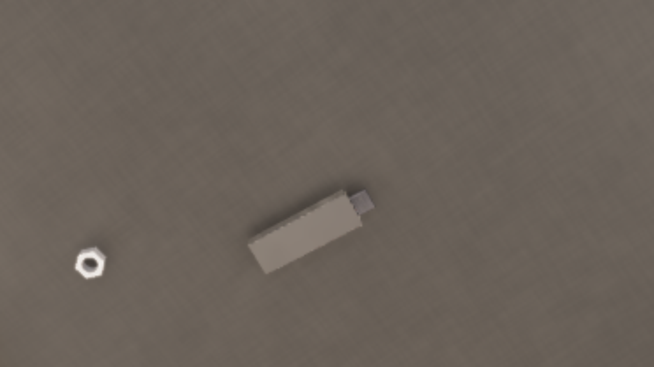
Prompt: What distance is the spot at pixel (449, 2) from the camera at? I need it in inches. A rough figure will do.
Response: Roughly 12 inches.

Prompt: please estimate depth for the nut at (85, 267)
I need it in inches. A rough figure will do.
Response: Roughly 13 inches.

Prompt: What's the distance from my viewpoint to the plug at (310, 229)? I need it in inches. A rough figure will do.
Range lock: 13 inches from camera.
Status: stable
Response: 13 inches.

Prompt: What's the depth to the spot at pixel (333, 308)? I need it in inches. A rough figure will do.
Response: Roughly 14 inches.

